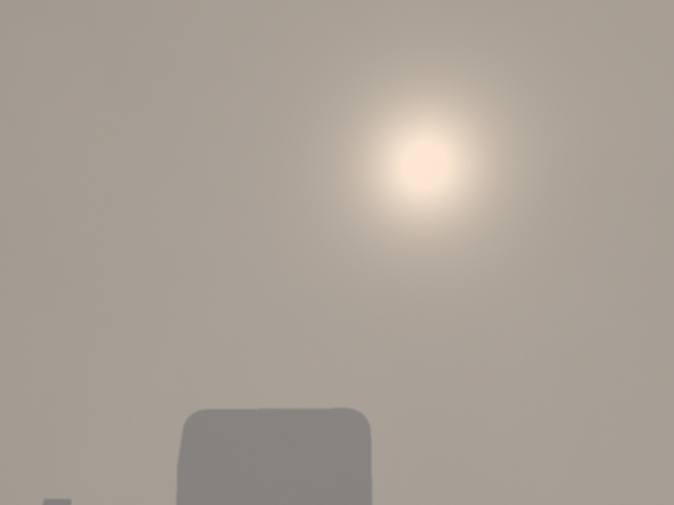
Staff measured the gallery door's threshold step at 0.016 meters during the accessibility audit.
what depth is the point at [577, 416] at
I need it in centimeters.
15.9 cm

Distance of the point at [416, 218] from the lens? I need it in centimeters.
16.5 cm

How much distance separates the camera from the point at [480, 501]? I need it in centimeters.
15.8 cm

